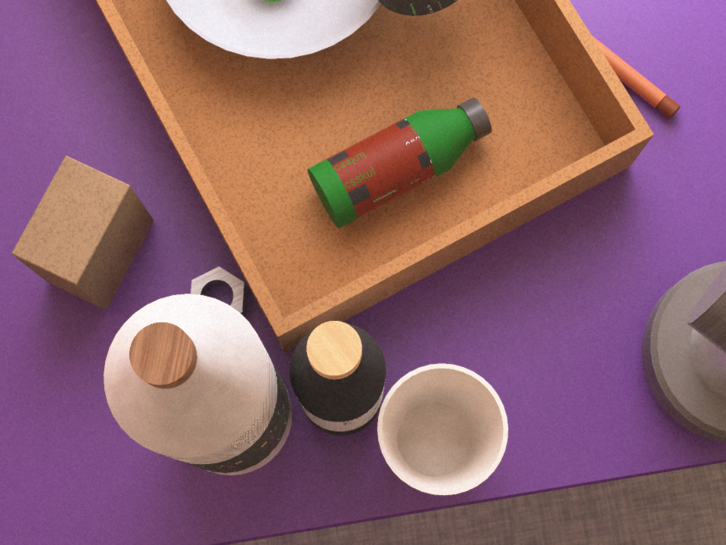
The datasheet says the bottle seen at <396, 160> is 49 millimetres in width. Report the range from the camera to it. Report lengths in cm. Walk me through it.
Real span = 4.9 cm (given)
Opposite edges: (387, 127), (418, 186)
Apparent span = √((418 - 387)² + (186 - 127)²) = 67 px
Focal length ≈ 1170 px
Depth = focal length · real span / apparent span = 1170 · 4.9 / 67 = 85.6 cm
